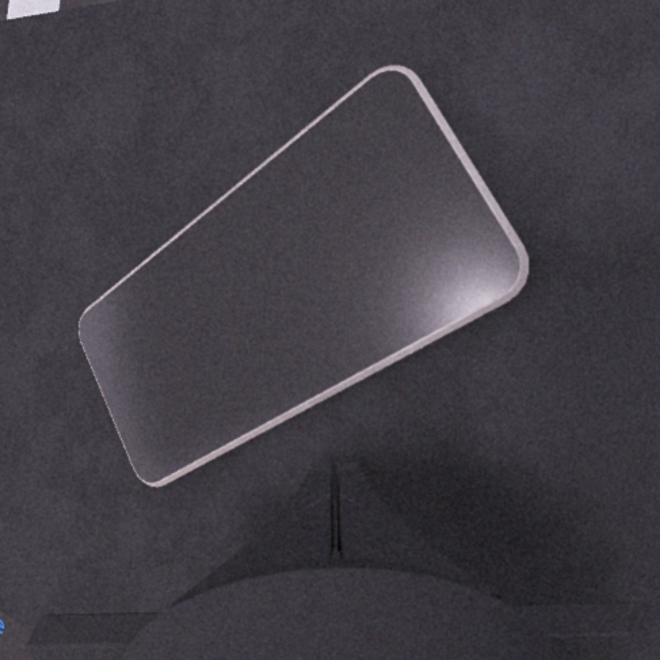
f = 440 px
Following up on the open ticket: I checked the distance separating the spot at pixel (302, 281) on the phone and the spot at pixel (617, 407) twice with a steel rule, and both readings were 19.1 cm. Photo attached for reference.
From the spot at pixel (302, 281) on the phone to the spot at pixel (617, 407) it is 19.1 cm.
